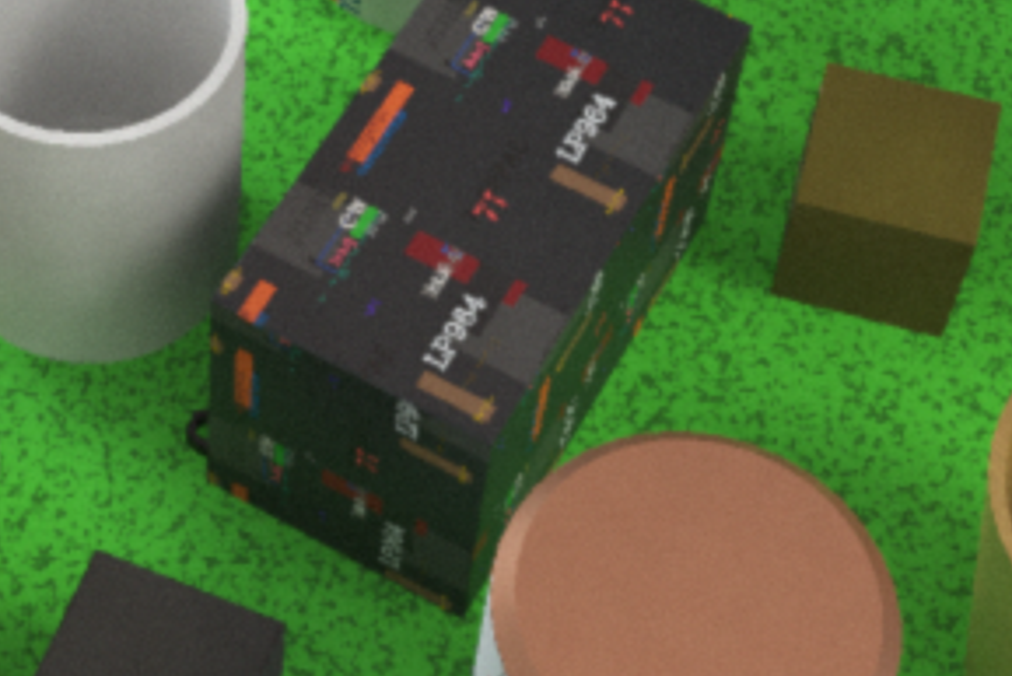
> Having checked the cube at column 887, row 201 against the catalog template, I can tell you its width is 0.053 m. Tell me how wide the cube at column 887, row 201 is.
0.053 m
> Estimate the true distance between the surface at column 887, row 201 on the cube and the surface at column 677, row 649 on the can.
Roughly 0.223 m
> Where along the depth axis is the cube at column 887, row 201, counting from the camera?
Roughly 0.925 m
